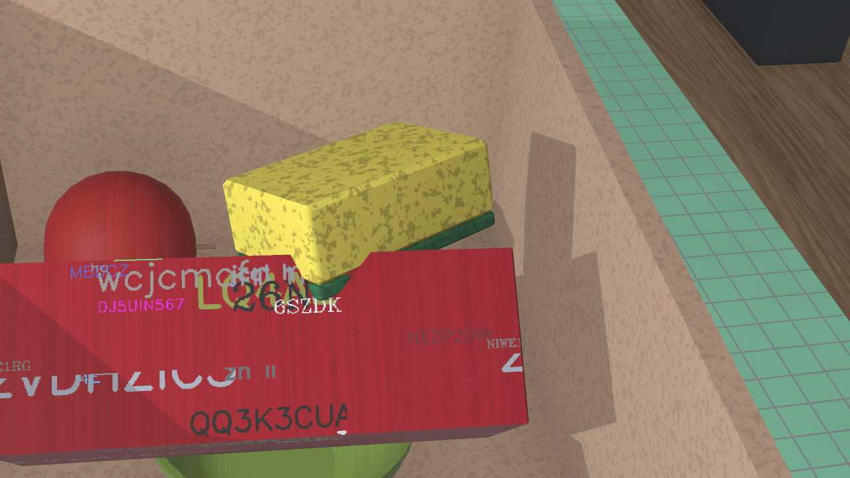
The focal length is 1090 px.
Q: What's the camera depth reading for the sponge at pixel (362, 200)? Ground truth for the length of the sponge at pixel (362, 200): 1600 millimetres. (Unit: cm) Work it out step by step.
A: 1600 millimetres can't be right, so I'll go by the picture.
Real size ≈ 10.9 cm
Endpoints: (239, 251), (488, 166)
Size in the image = sqrt((488 - 239)^2 + (251 - 166)^2) = 263 px
Depth = focal length * real size / size in the image = 1090 * 10.9 / 263 = 45.2 cm
